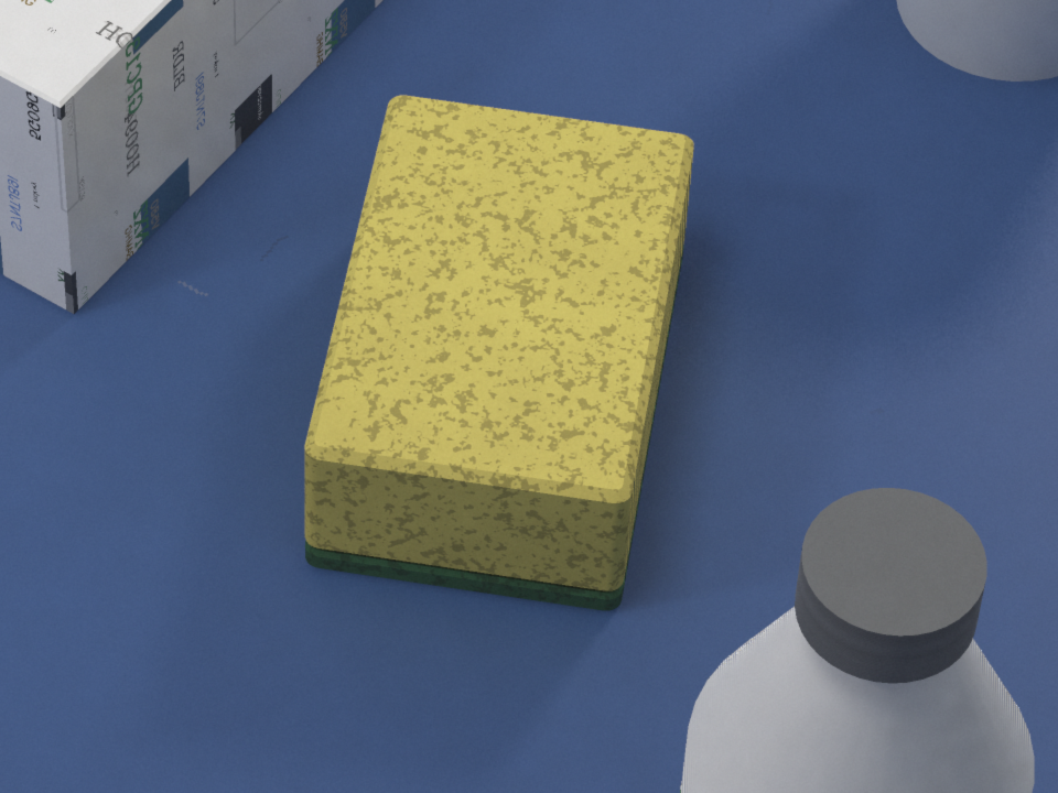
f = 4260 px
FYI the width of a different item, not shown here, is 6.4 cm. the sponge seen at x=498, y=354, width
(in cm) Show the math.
Distance ~ 89.8 cm
Edge pixels: (335, 321), (660, 379)
Span in pixels = sqrt((660 - 335)**2 + (379 - 321)**2) = 330 px
Physical span = distance * span in pixels / focal length = 89.8 * 330 / 4260 = 7.0 cm
